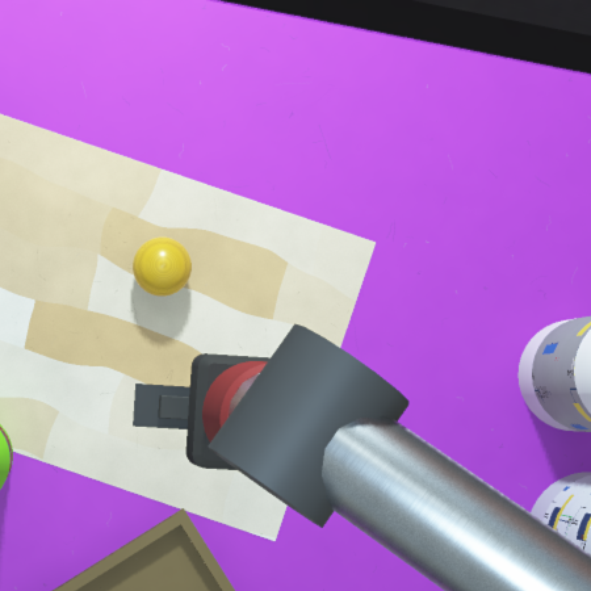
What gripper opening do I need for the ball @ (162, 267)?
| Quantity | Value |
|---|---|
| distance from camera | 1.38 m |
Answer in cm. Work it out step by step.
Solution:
Distance from the camera = 138.0 cm (as stated)
Edge pixels: (133, 267), (191, 267)
Apparent size = 191 - 133 = 58 px
Focal length ≈ 2070 px
Real size = distance from the camera × apparent size / focal length = 138.0 × 58 / 2070 = 3.9 cm
